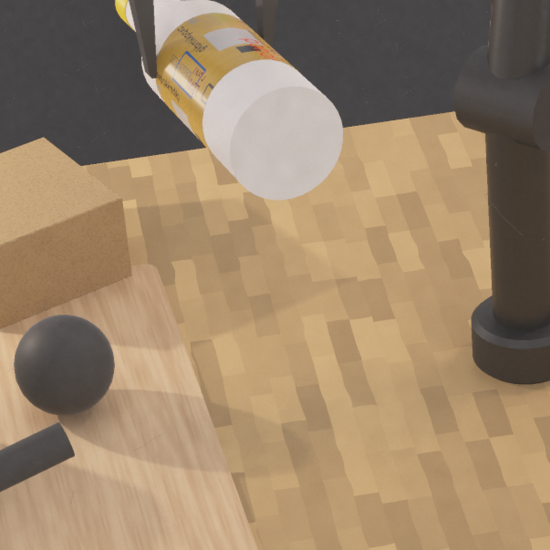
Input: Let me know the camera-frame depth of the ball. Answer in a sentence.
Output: The camera is 5.6 ft from the ball.
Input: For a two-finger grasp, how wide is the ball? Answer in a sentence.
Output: It measures about 0.2 ft.
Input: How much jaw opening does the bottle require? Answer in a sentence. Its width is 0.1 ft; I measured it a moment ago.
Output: You said it's 0.1 ft.
